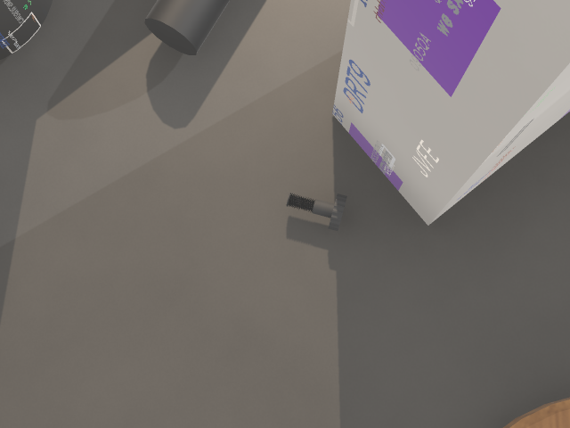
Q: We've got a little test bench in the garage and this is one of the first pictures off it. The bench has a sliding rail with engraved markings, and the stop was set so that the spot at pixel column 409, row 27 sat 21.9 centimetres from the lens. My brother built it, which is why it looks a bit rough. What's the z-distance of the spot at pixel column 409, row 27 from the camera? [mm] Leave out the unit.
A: 219
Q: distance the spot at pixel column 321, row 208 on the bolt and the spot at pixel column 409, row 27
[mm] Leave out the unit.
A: 116
